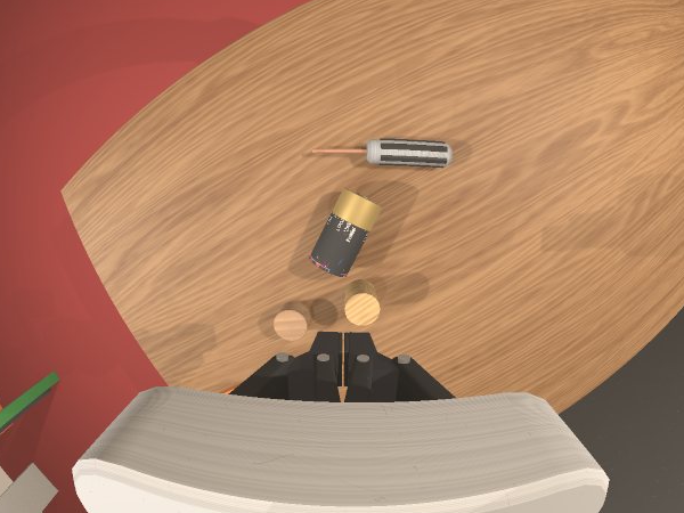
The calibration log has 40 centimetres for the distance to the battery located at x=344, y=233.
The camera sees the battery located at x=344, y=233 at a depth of 40 centimetres.
